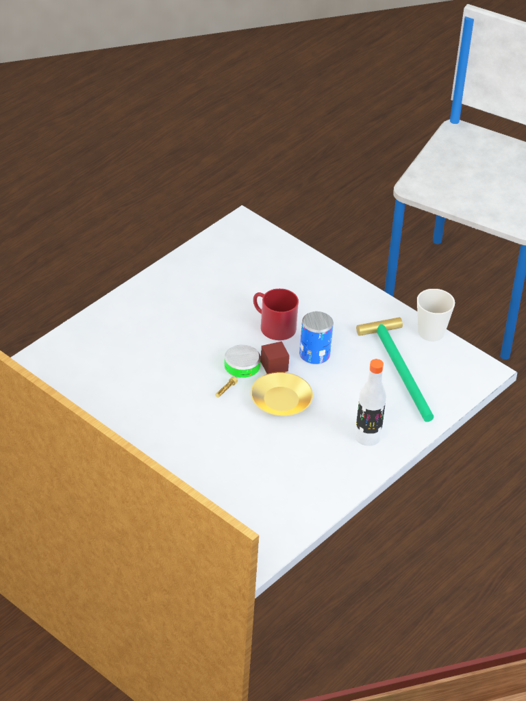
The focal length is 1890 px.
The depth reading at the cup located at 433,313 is 4.47 meters.
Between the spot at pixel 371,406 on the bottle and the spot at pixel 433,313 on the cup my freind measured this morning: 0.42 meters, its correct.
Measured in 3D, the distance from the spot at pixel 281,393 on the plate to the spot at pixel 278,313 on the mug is 0.23 meters.
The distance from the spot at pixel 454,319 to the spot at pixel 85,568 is 1.85 meters.
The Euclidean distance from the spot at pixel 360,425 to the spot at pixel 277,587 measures 0.82 meters.
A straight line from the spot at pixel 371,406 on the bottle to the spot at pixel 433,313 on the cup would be 0.42 meters long.
